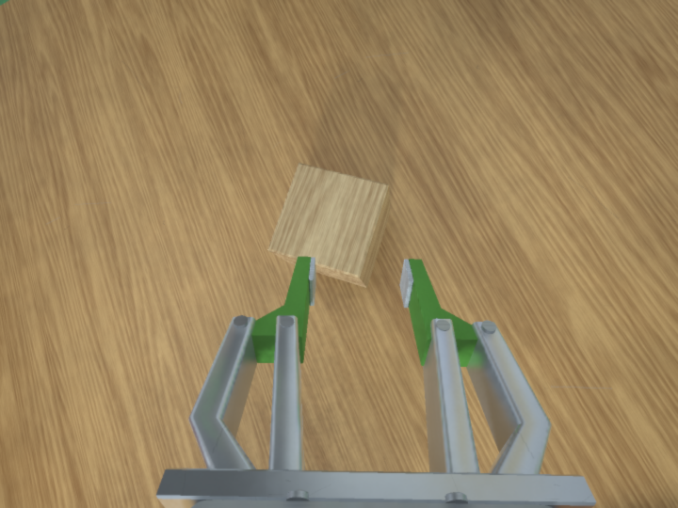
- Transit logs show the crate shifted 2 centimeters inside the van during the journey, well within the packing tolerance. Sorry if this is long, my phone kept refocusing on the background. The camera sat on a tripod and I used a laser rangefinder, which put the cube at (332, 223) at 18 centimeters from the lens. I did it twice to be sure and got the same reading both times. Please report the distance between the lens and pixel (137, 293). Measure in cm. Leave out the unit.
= 25
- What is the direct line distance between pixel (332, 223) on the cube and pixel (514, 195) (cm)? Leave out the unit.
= 12
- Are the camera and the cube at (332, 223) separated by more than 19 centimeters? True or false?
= False
